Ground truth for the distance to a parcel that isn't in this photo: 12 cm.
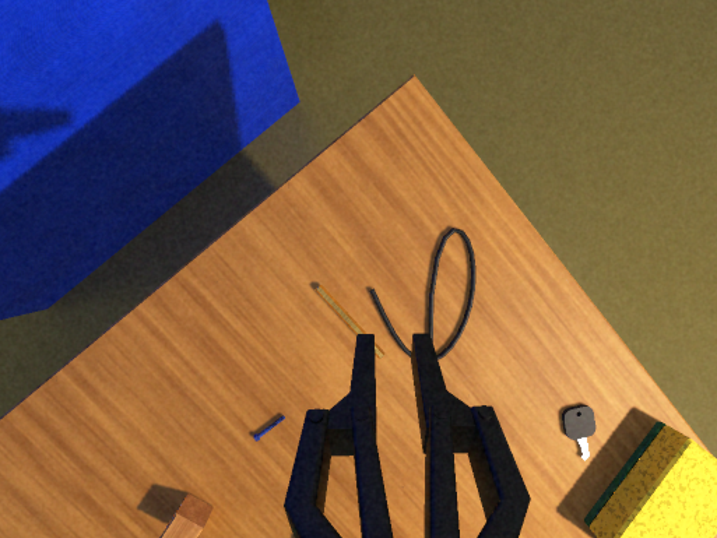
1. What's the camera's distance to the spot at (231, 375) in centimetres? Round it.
~28 cm
